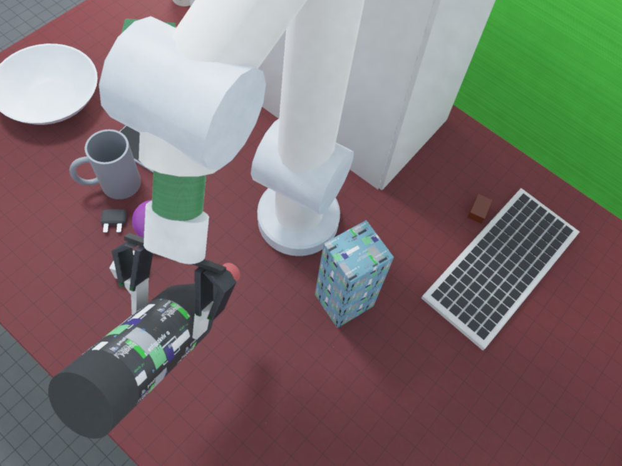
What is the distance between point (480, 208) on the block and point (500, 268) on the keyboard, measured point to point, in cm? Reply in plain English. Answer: It comes to 11.6 cm.
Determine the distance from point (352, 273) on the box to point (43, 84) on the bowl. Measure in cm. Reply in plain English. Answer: The distance is about 75 cm.
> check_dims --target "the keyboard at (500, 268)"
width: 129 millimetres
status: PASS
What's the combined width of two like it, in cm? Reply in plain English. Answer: Going by the figure you gave, it's 25.8 cm.
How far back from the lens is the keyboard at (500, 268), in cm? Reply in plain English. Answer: It's 106.4 cm away.
